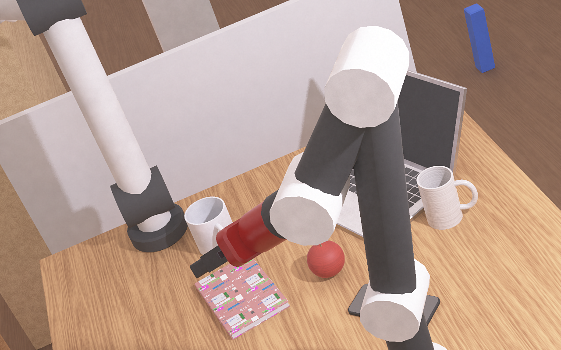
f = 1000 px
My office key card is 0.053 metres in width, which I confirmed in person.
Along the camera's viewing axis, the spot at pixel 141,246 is 2 metres out.
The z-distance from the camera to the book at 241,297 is 1.8 metres.
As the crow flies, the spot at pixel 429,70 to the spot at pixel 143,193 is 1.9 metres.
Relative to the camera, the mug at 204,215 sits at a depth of 2 metres.
